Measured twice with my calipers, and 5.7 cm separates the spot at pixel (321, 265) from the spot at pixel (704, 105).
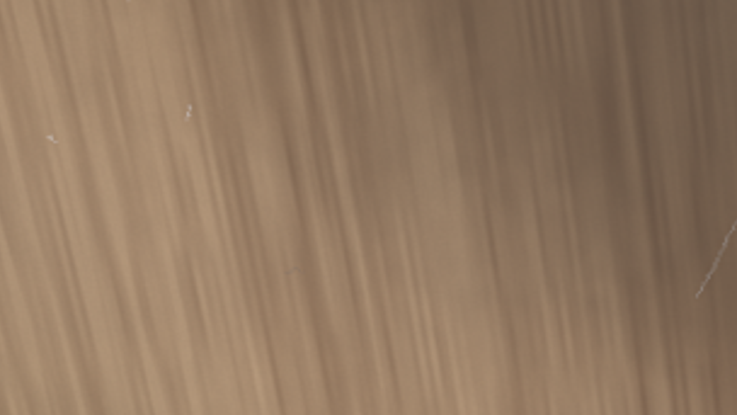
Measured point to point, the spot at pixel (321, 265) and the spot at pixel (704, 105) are 5.7 cm apart.
